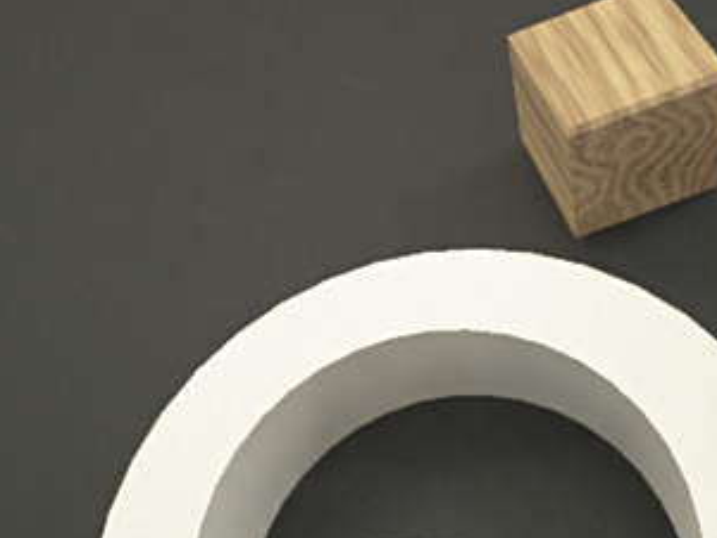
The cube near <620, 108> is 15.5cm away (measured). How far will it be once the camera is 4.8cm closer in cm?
It works out to 10.7cm.
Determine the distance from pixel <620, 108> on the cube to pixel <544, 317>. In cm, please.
Straight line: 4.2cm.
